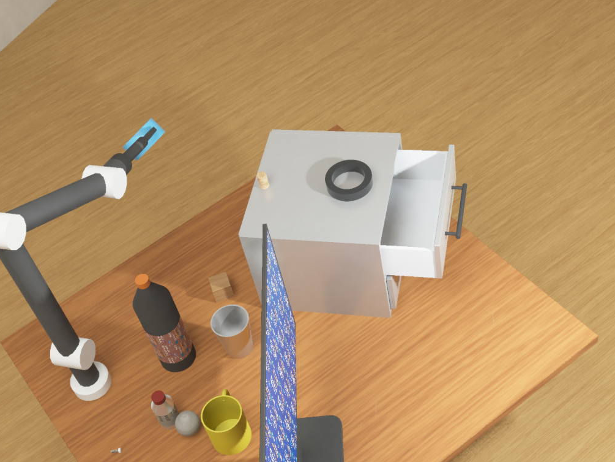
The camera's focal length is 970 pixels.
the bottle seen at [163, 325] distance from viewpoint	2.2 meters.
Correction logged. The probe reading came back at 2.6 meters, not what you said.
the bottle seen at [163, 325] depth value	2.6 meters.
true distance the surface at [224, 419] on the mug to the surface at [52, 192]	0.8 meters.
